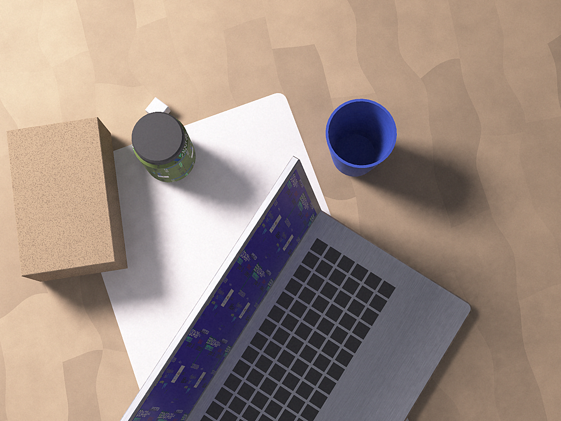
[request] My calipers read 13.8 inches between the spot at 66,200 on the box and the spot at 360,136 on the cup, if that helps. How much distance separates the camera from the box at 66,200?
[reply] roughly 37.7 inches
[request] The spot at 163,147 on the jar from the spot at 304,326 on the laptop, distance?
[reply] roughly 10.2 inches
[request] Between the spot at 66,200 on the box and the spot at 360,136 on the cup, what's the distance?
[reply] 13.8 inches
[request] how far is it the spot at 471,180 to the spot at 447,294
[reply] roughly 5.6 inches
